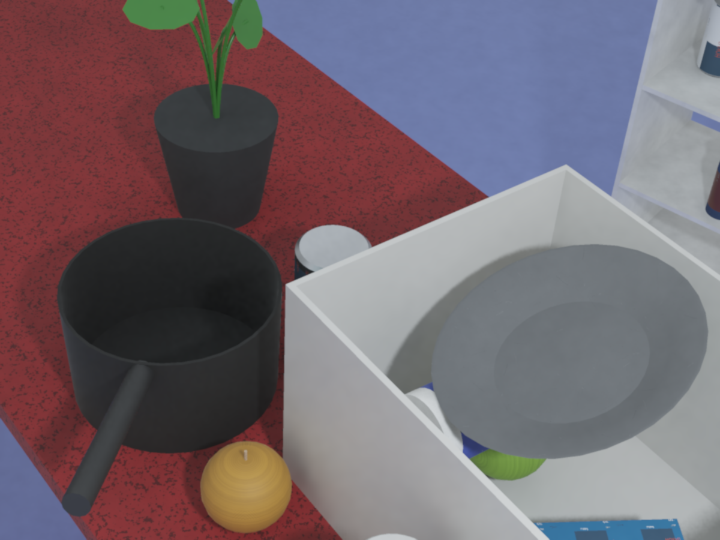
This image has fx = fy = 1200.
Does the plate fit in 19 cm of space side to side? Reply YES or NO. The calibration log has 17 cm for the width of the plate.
YES
